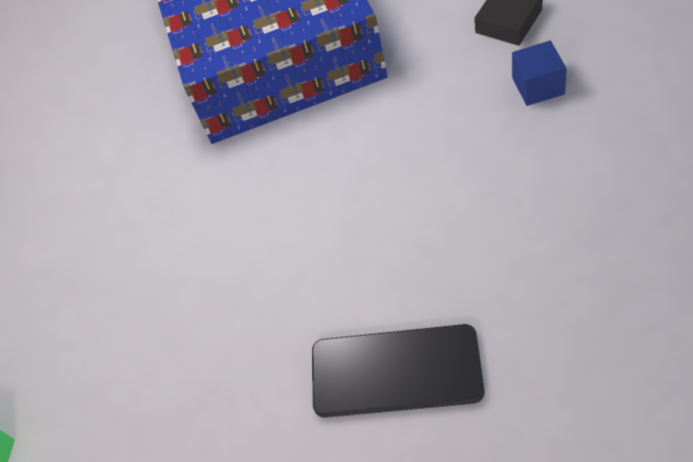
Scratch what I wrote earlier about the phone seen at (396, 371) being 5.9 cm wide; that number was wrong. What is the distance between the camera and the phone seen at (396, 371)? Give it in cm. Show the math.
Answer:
Physical size: about 7.1 cm
Edges: (391, 332), (399, 410)
Size in the image = sqrt((399 - 391)^2 + (410 - 332)^2) = 78 px
Focal length: about 840 px
Distance from the camera = focal length * physical size / size in the image = 840 * 7.1 / 78 = 76.5 cm
